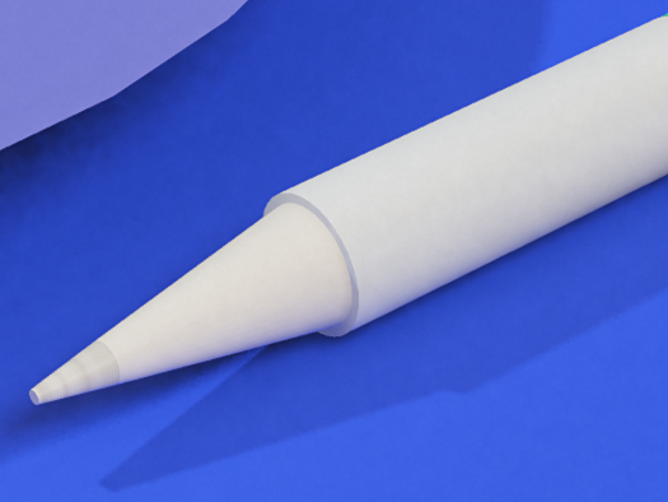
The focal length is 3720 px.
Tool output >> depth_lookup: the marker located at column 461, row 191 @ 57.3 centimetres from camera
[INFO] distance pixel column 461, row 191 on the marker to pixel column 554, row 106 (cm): 2.4
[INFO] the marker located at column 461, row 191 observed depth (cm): 57.3
